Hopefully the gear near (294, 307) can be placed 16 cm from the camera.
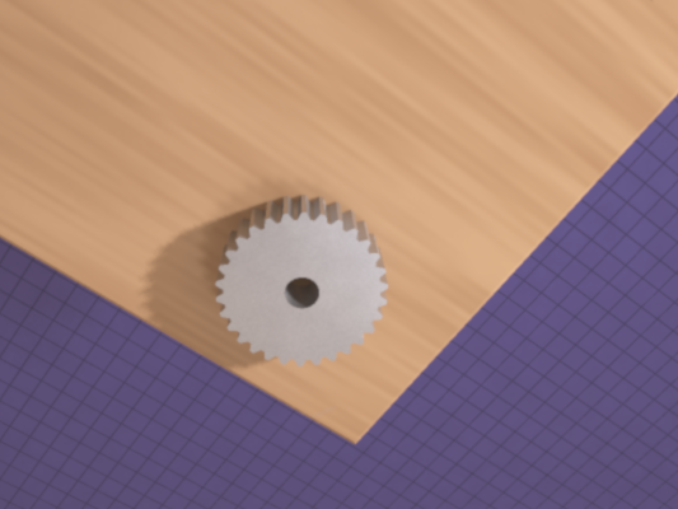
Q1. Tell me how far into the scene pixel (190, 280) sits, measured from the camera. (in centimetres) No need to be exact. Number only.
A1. 21

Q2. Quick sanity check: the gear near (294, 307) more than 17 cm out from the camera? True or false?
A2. true

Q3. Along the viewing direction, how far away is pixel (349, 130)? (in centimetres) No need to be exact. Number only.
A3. 20

